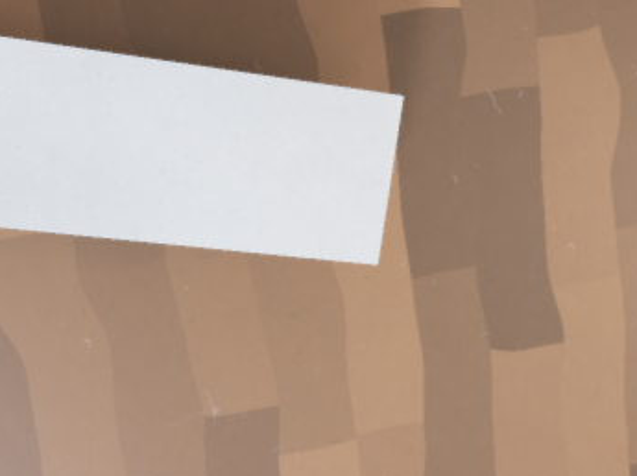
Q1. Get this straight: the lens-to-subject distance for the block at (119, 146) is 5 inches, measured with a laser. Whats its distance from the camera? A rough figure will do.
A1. The distance from the camera to the block at (119, 146) is 5 inches.

